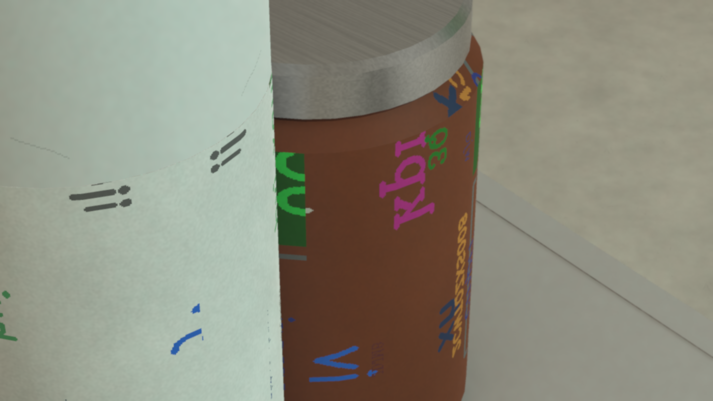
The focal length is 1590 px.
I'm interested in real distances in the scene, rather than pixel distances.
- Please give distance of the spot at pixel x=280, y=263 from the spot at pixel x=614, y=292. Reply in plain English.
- My estimate is 14.8 centimeters.
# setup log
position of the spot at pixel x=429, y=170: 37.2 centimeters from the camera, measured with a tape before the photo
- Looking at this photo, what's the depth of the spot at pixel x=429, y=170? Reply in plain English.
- It's 37.2 centimeters.
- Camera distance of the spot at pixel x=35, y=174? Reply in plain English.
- The camera is 27.3 centimeters from the spot at pixel x=35, y=174.
